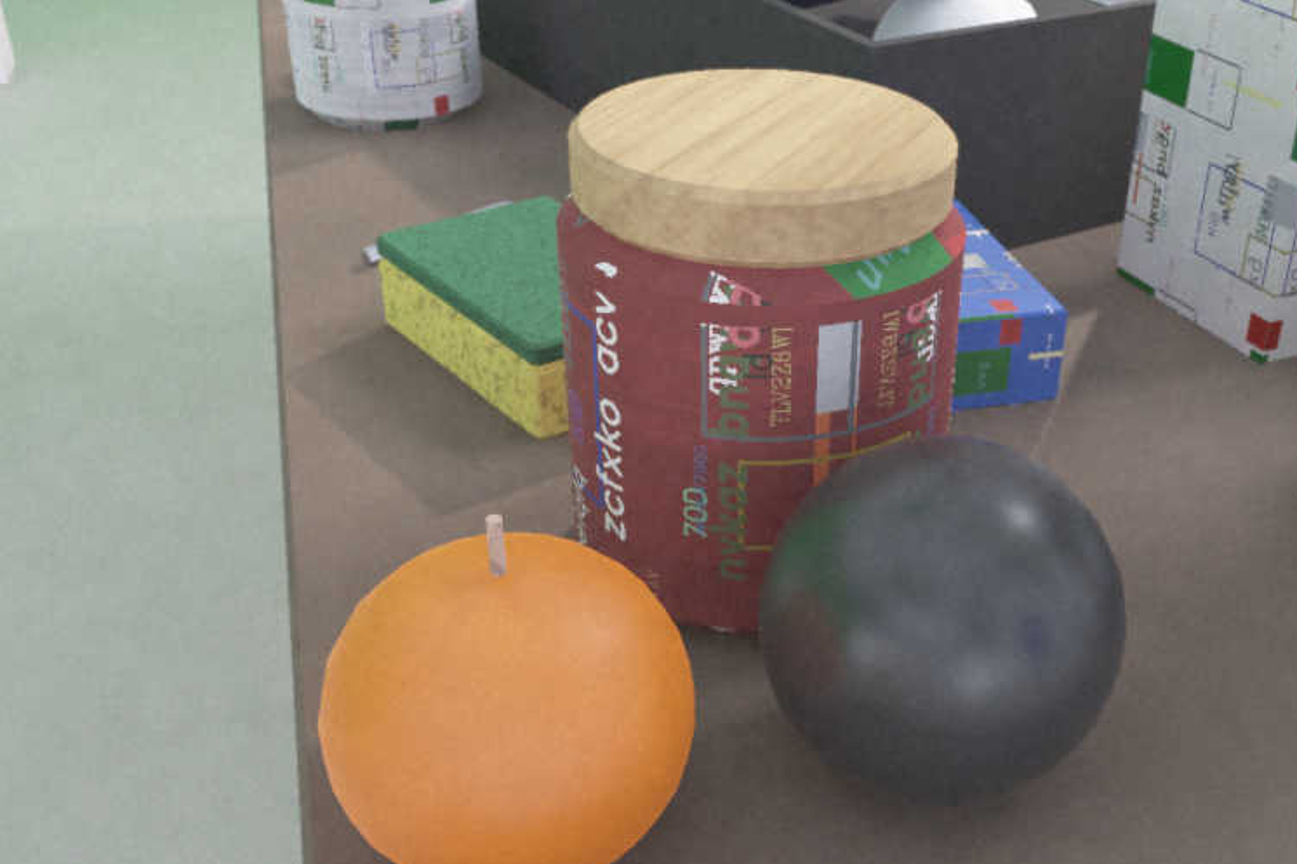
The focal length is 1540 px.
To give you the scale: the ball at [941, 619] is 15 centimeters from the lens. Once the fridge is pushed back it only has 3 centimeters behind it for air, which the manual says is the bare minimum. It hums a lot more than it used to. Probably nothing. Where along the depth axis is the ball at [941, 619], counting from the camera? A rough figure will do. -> 15 centimeters
